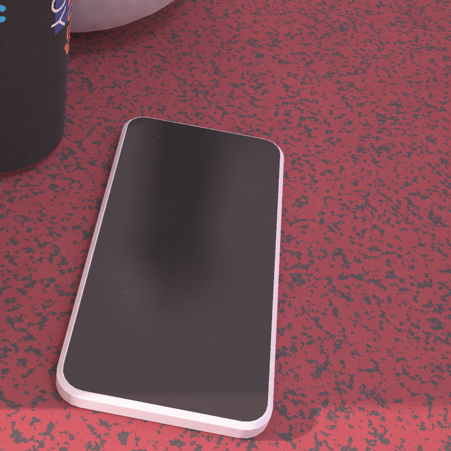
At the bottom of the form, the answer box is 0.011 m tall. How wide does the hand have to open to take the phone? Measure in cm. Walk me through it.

Distance ≈ 28.9 cm
Opposite edges: (87, 256), (278, 293)
Span in the image = √((278 − 87)² + (293 − 256)²) = 195 px
Focal length ≈ 810 px
Physical span = distance × span in the image / focal length = 28.9 × 195 / 810 = 7.0 cm
